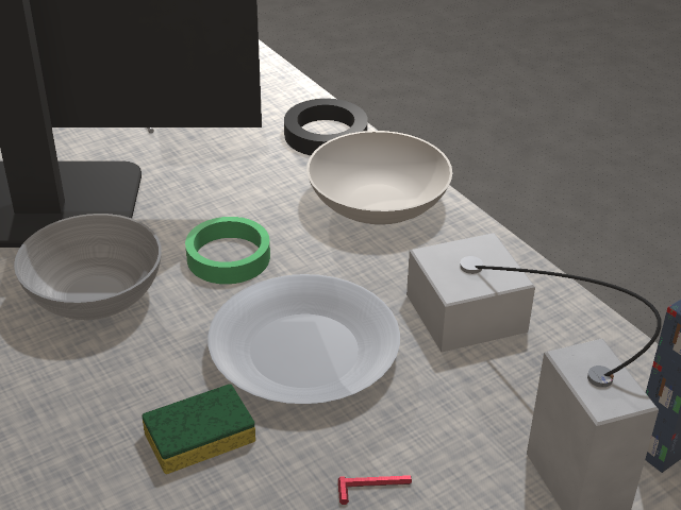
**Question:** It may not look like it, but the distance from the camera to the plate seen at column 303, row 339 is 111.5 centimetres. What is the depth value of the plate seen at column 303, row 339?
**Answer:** 111.5 centimetres

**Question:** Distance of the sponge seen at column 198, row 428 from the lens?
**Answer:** approximately 98.5 centimetres

